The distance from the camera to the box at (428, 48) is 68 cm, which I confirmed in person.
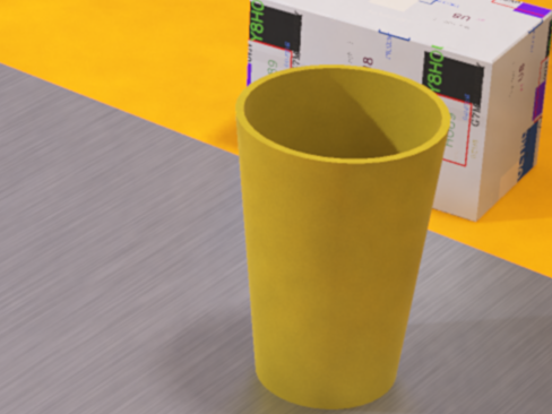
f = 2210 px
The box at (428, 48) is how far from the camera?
68 cm
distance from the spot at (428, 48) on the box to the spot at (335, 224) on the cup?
12.9 cm
